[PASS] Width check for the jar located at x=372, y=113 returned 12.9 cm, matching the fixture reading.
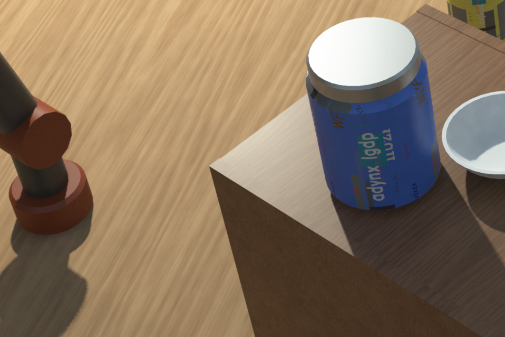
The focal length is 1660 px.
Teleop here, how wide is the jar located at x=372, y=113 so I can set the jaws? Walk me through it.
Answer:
Real size ≈ 12.9 cm (as stated)
Answer: 12.9 cm
